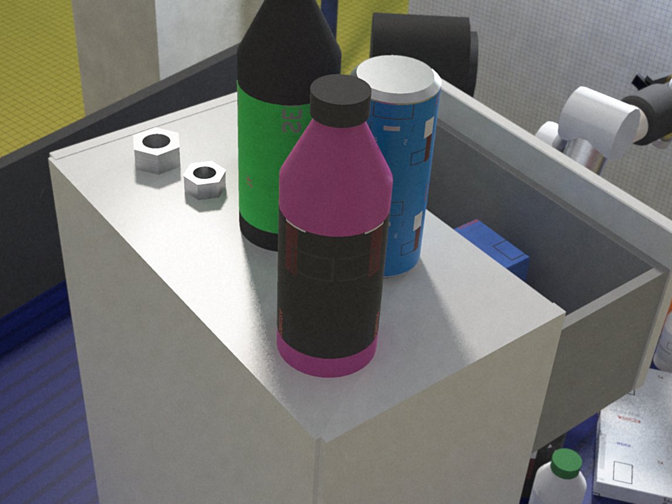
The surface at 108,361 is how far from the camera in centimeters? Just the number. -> 80.8
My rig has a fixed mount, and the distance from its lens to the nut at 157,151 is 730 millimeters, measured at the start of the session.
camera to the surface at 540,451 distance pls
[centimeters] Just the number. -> 110.7
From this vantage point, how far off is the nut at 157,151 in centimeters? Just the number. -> 73
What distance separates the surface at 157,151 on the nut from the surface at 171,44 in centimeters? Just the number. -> 136.5
